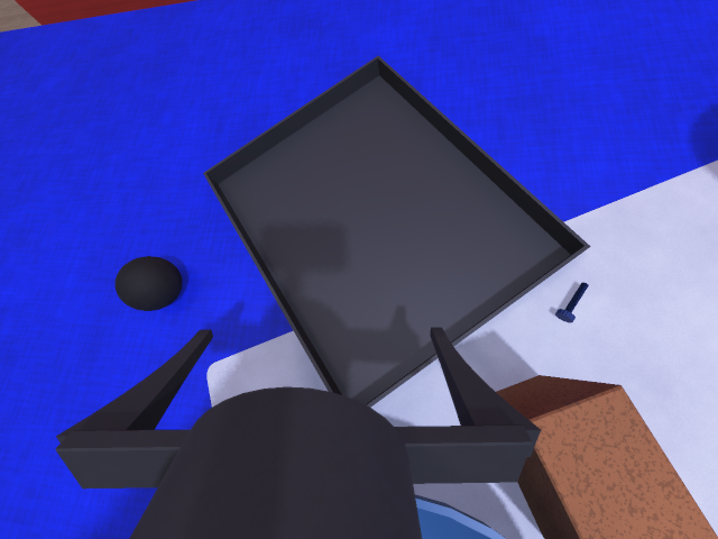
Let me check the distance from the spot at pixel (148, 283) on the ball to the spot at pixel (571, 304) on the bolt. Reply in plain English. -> Estimated: 271 millimeters.
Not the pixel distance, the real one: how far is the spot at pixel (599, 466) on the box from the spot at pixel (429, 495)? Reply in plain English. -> Close to 98 millimeters.
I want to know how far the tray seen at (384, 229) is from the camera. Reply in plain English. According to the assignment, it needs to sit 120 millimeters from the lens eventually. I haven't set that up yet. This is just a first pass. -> It's 211 millimeters away.
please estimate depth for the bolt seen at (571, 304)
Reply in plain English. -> Around 174 millimeters.
